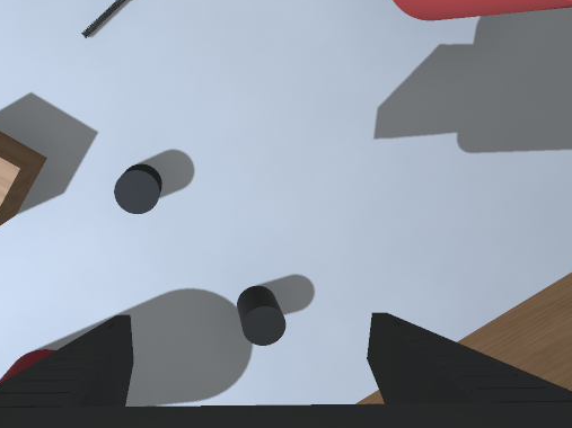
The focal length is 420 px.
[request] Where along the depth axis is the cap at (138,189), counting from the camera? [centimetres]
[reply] Approx. 20.4 centimeters.
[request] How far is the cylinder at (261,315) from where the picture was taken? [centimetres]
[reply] Approx. 23.3 centimeters.
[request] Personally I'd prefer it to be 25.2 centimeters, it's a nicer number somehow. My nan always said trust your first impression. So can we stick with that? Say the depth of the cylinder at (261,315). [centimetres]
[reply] Approx. 23.3 centimeters.
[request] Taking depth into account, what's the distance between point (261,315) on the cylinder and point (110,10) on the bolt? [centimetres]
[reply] Approx. 17.8 centimeters.
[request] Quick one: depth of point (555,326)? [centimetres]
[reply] Approx. 113.8 centimeters.
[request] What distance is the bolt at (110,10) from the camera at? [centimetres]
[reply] Approx. 19.5 centimeters.
